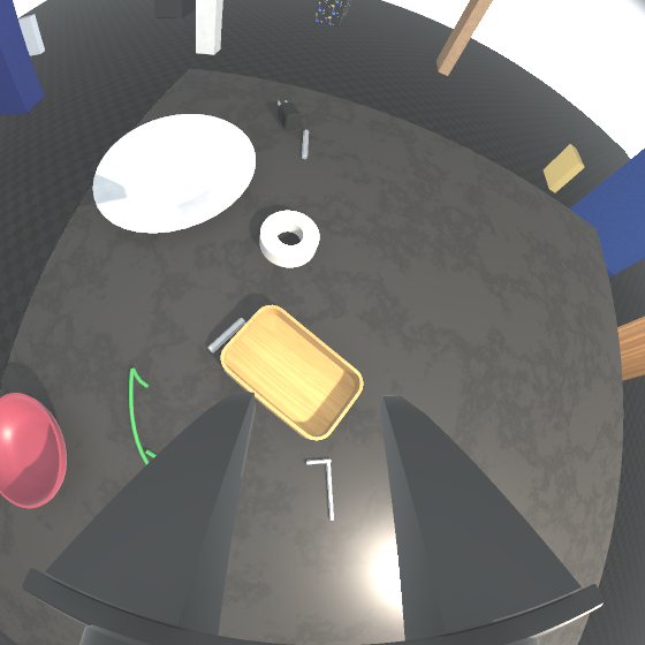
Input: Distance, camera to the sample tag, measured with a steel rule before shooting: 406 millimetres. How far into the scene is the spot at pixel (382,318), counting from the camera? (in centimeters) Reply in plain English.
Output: The depth of the spot at pixel (382,318) is 39.3 cm.
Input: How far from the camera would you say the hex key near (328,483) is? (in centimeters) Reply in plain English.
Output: The depth of the hex key near (328,483) is 31.6 cm.
